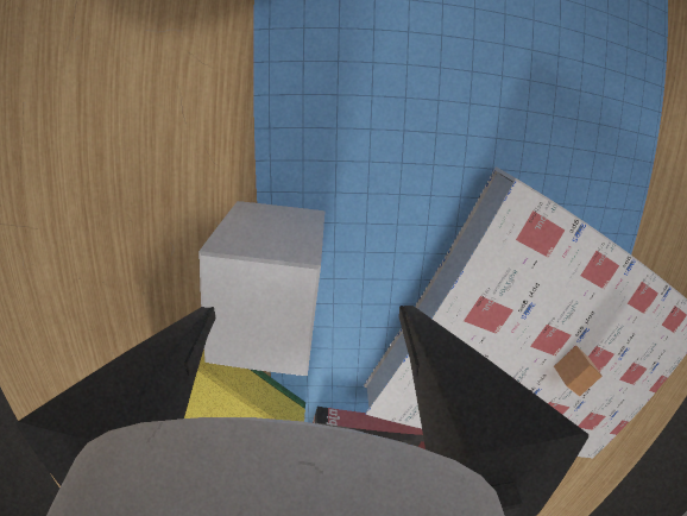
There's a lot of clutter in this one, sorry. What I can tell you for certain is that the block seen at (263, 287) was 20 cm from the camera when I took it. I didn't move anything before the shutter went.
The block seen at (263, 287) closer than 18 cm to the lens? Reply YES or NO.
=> NO
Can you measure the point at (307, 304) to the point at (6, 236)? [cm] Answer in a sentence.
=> It comes to 32.2 cm.
